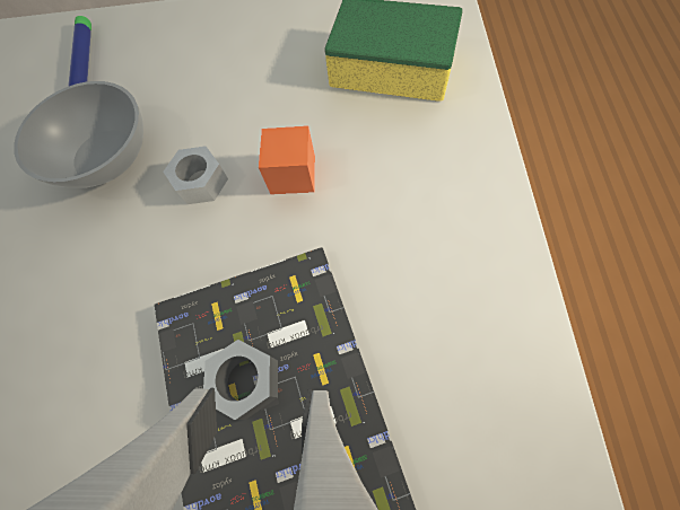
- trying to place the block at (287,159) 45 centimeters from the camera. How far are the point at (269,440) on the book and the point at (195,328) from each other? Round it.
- 9 centimeters
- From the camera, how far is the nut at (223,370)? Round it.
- 22 centimeters
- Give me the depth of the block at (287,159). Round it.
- 27 centimeters
